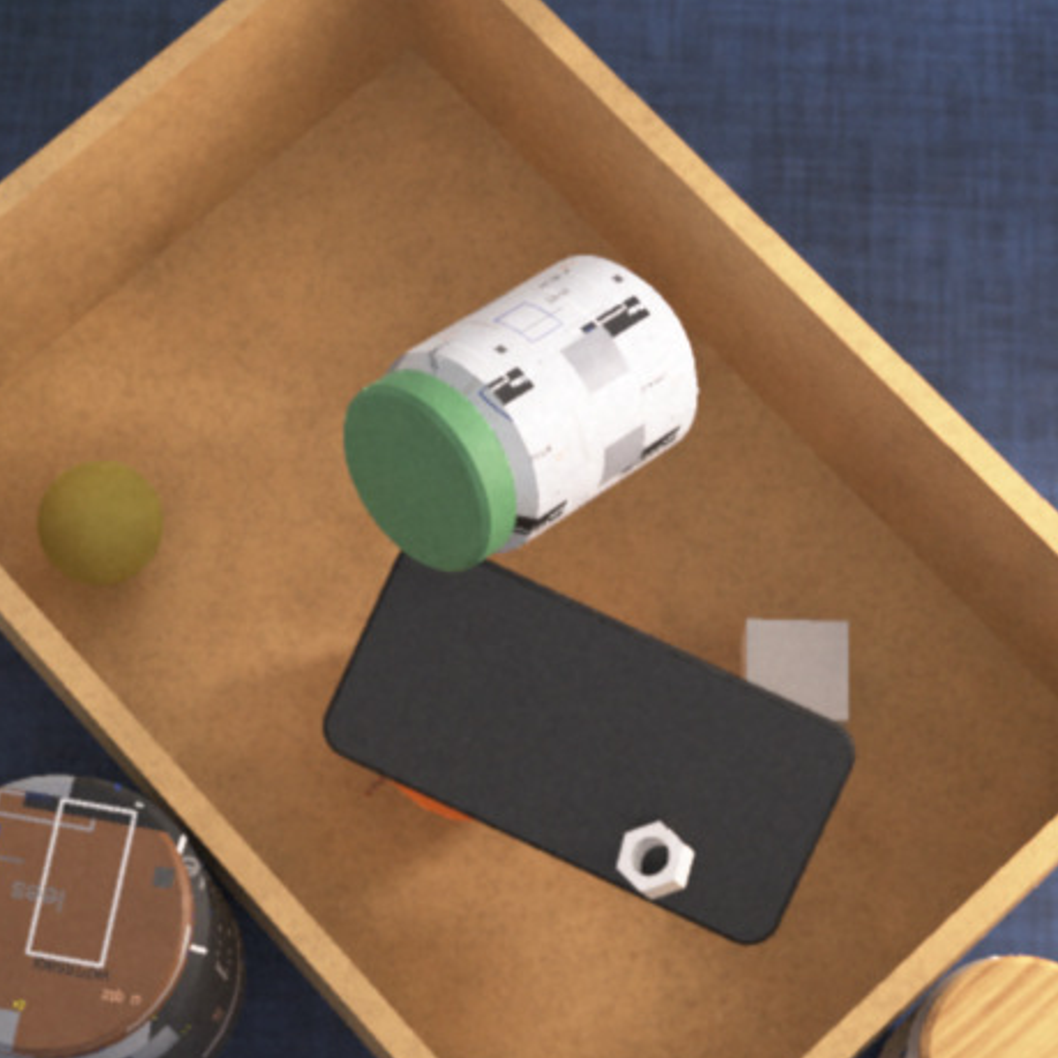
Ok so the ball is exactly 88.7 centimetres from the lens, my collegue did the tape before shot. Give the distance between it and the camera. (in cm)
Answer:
88.7 centimetres from the camera.
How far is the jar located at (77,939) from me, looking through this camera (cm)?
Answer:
76.4 centimetres.
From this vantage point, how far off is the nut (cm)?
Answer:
It's 81.9 centimetres away.
